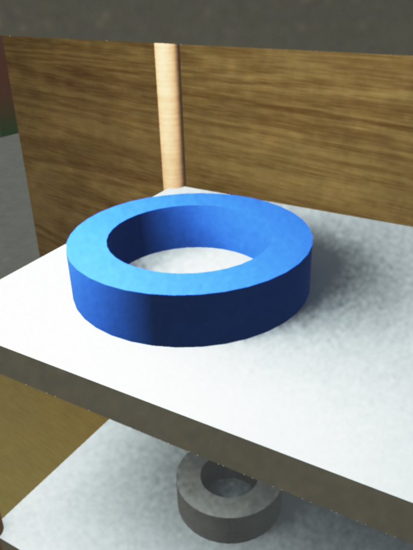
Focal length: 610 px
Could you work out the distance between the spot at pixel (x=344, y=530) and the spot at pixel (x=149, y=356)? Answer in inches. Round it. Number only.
7
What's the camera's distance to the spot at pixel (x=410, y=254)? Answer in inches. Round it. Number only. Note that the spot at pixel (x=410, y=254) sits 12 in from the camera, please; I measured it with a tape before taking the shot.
12
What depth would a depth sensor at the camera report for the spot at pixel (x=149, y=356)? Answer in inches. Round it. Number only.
9
